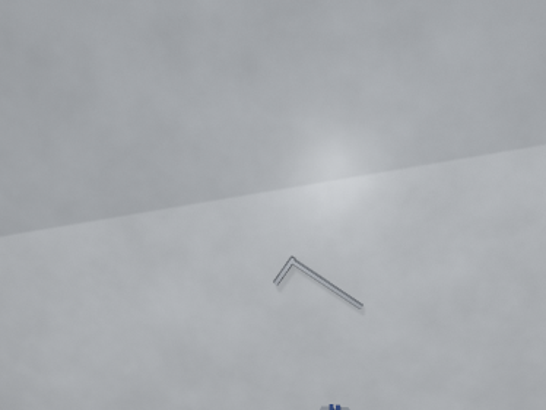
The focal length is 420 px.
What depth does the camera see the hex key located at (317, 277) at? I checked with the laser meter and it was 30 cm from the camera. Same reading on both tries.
That's 30 cm.
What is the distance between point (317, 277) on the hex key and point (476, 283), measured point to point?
It comes to 11.3 cm.
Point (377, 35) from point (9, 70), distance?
24.7 cm
